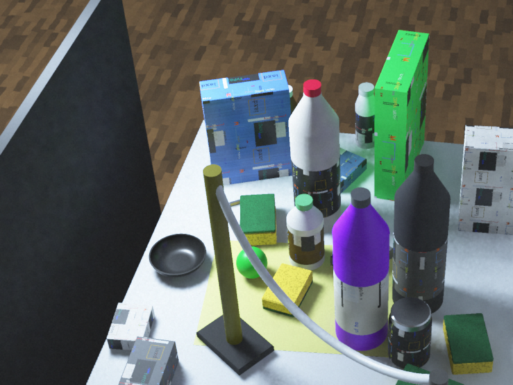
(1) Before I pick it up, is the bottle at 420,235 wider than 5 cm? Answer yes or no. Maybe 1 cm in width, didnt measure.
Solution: Yes
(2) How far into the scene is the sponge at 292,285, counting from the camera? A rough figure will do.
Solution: 178 cm
